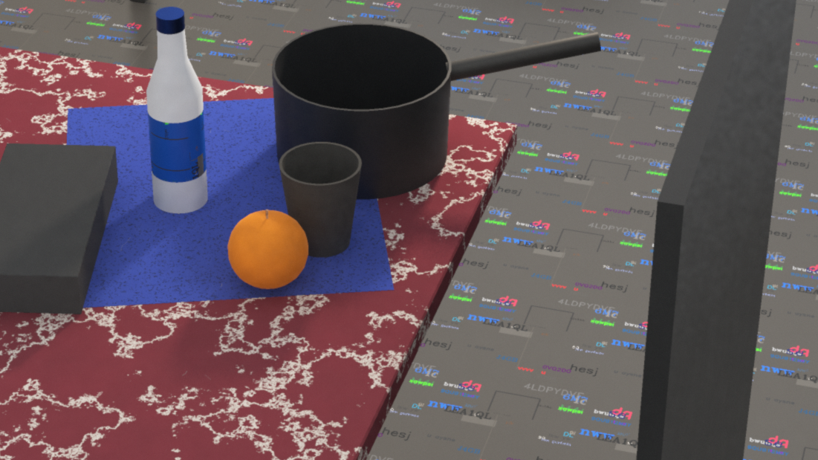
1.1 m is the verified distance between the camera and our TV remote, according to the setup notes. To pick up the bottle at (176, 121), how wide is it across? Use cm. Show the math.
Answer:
Distance from the camera ~ 234.4 cm
Opposite edges: (148, 111), (203, 108)
Apparent span = sqrt((203 - 148)**2 + (111 - 108)**2) = 55 px
Focal length ~ 2190 px
Real span = distance from the camera * apparent span / focal length = 234.4 * 55 / 2190 = 5.9 cm
